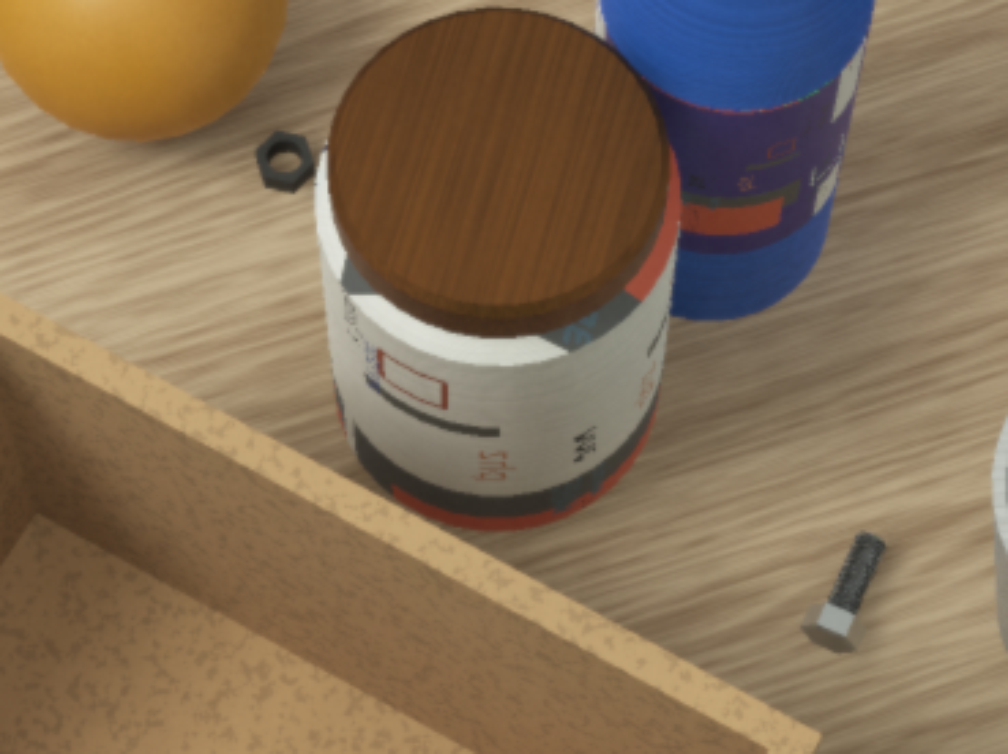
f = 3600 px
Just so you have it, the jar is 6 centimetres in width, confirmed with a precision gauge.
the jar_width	6 centimetres
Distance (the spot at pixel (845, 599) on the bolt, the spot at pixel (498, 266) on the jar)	12 centimetres
